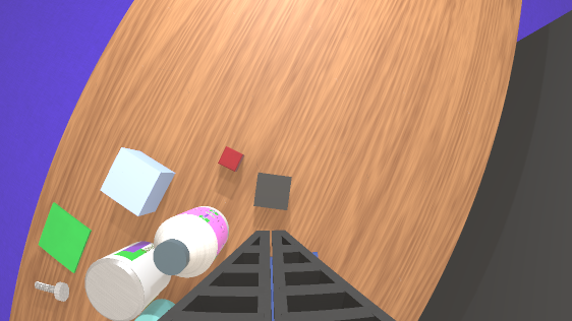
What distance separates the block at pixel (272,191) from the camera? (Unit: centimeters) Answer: About 37.6 cm.
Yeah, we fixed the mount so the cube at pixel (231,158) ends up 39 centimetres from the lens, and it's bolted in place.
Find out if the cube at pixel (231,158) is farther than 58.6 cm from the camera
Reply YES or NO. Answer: NO.
